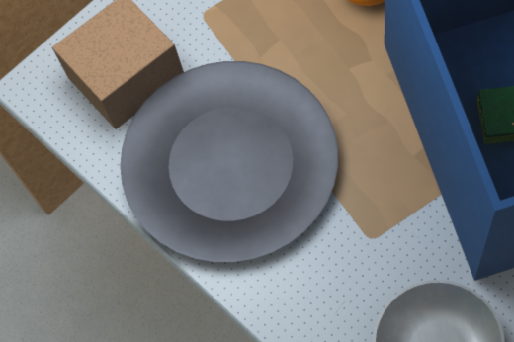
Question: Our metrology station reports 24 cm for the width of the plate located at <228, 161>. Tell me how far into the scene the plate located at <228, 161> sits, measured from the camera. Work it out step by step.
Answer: Actual span ≈ 24.0 cm (from the question)
Edges: (121, 161), (337, 161)
Span in the image = 337 - 121 = 216 px
Focal length ≈ 1160 px
Distance from the camera = focal length · actual span / span in the image = 1160 · 24.0 / 216 = 128.9 cm
